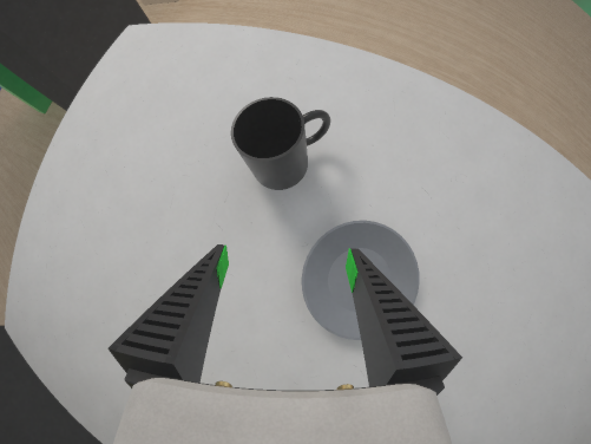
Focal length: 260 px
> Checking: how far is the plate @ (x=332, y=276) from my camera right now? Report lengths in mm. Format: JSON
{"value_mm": 316}
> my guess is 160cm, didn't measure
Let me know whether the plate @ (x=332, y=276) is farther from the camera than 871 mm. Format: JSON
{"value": false}
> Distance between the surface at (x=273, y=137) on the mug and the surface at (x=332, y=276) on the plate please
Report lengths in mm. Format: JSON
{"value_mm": 200}
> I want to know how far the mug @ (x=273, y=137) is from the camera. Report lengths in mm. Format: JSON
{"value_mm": 347}
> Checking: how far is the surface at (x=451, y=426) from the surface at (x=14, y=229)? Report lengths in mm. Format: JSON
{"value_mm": 2406}
